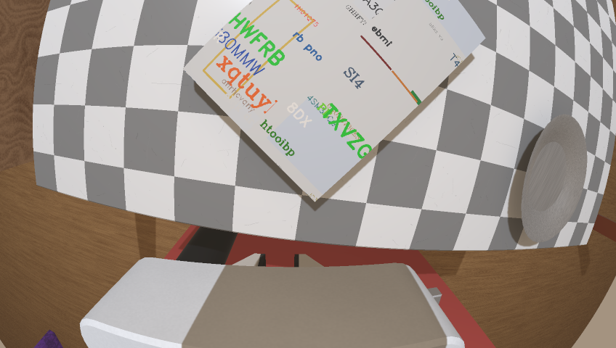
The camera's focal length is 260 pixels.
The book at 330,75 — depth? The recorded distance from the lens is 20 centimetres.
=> 20 centimetres
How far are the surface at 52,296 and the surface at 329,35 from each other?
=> 260.8 centimetres
